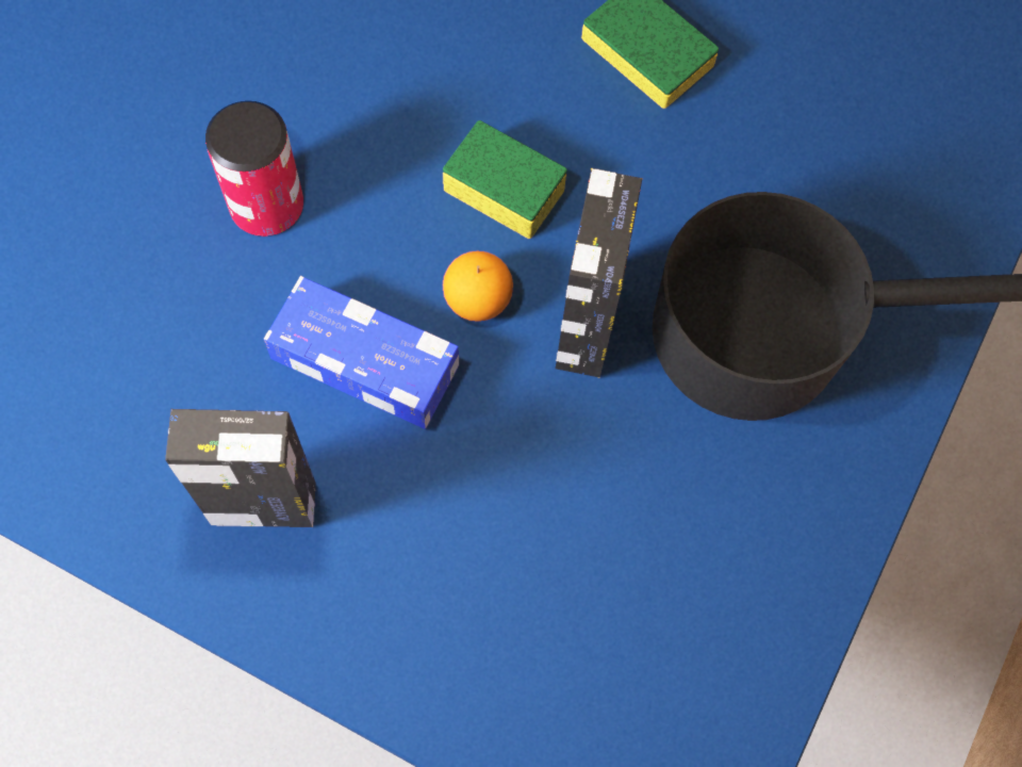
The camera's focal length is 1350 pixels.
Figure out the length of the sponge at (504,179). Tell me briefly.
About 9.8 centimeters, I think.

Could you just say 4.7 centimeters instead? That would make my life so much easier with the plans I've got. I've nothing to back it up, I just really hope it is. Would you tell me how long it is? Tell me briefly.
I'd put the sponge at (504,179) at 9.8 centimeters.

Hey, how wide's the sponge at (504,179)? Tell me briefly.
Around 6.9 centimeters, I'd say.

